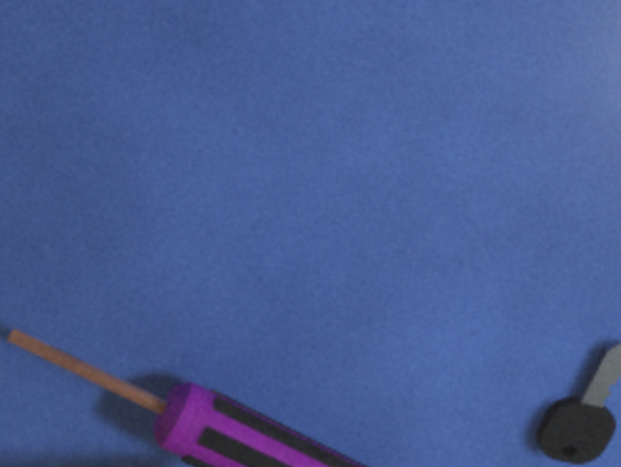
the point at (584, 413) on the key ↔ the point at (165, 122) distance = 14.1 cm
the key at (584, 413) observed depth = 18.8 cm
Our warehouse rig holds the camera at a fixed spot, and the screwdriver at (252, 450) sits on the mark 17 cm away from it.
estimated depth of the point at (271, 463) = 17.1 cm
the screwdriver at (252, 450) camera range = 17 cm
